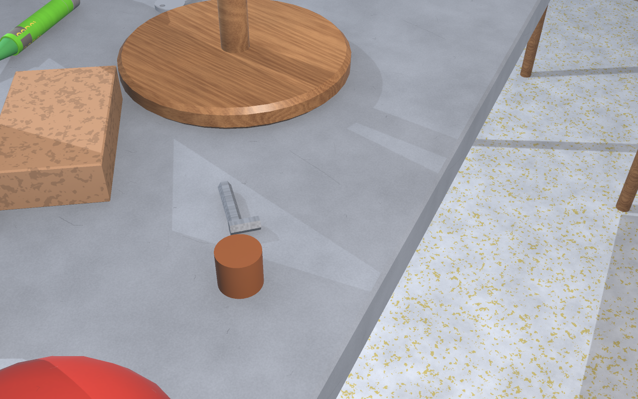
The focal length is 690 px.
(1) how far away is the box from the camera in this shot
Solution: 33.8 cm
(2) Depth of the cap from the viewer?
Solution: 28.1 cm
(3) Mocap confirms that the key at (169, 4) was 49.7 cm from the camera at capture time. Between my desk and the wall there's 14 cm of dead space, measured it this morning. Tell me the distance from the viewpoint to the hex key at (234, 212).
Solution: 32.5 cm
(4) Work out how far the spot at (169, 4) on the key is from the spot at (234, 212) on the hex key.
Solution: 23.5 cm
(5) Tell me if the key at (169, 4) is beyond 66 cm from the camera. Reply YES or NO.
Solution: NO
